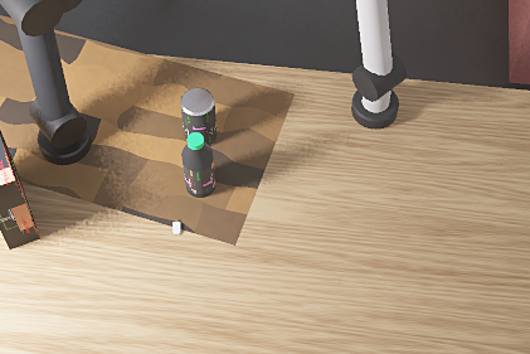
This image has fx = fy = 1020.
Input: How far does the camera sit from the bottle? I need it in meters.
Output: 1.88
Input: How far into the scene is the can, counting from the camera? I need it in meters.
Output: 1.94
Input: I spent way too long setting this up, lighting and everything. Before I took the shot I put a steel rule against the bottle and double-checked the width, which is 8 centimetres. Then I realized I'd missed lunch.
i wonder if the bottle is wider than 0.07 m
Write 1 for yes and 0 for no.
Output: 1
